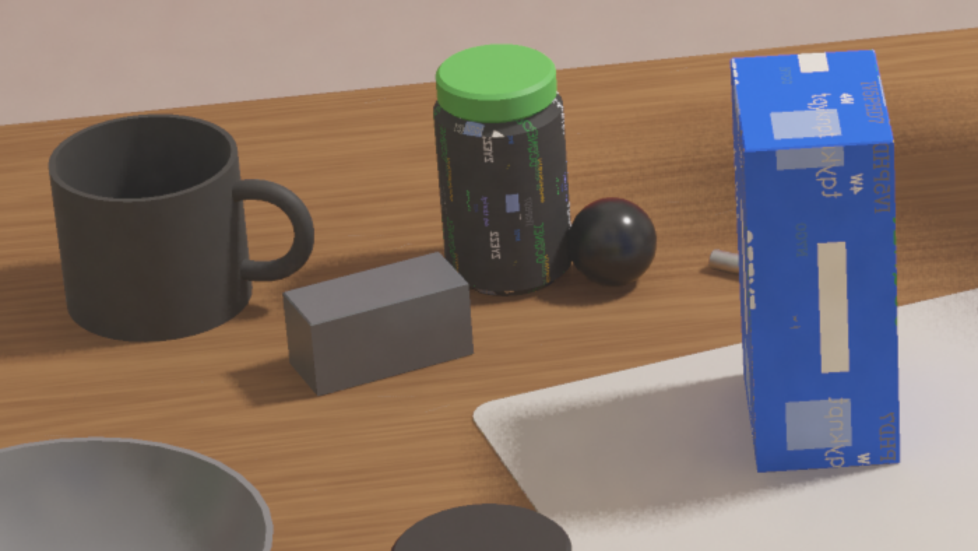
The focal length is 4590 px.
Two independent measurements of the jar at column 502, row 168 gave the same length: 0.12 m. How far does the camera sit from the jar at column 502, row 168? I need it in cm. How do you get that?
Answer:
Actual span = 12.0 cm (your figure)
Edge pixels: (494, 45), (510, 295)
Apparent span = √((510 - 494)² + (295 - 45)²) = 251 px
Distance from the camera = focal length × actual span / apparent span = 4590 × 12.0 / 251 = 219.4 cm
